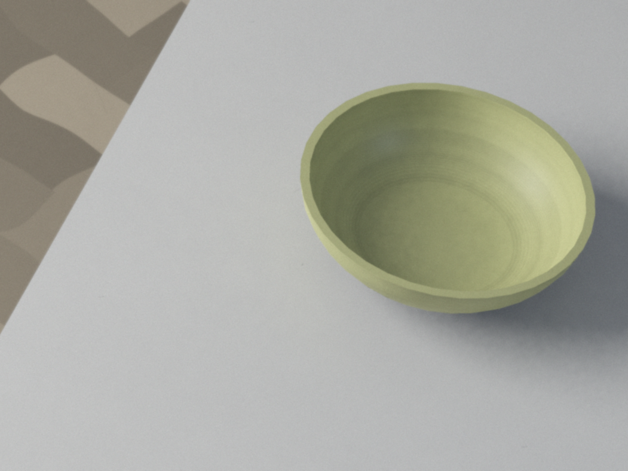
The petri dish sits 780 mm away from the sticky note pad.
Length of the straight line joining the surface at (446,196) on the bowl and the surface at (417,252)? 28 mm.
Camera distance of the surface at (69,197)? 1889 mm.
